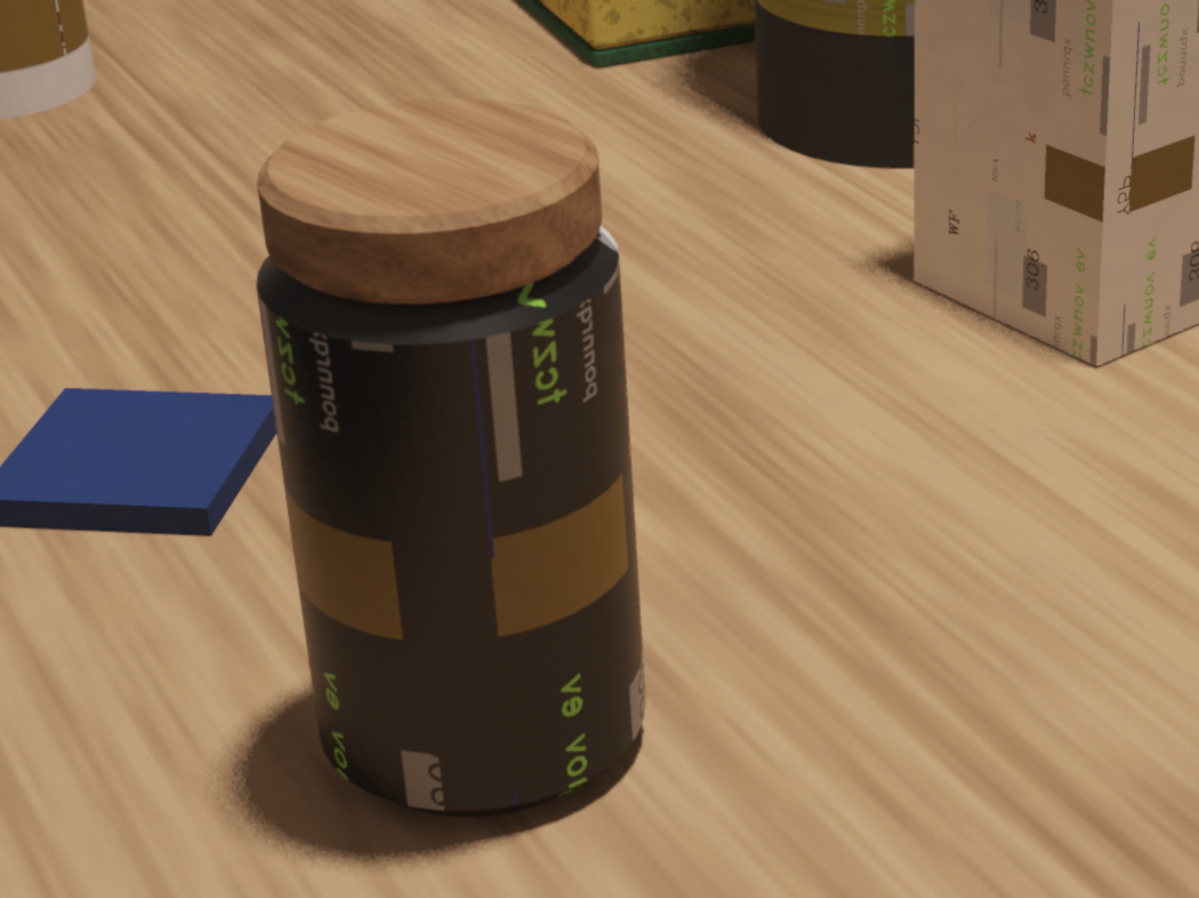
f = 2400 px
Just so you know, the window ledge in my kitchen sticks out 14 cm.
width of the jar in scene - 6 cm.
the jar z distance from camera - 39 cm.
